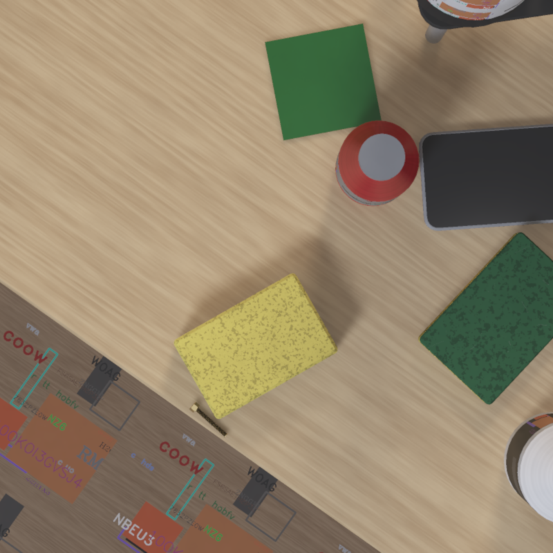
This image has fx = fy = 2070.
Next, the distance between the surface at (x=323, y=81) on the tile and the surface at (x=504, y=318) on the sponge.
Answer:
about 0.21 m
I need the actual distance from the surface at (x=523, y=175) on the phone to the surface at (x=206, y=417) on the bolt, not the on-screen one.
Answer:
about 0.29 m
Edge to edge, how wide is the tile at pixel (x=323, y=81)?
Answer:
about 0.07 m
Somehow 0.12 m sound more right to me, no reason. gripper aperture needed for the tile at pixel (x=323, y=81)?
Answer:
about 0.07 m
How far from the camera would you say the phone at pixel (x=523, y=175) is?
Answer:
about 1.48 m
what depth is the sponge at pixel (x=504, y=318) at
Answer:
about 1.47 m
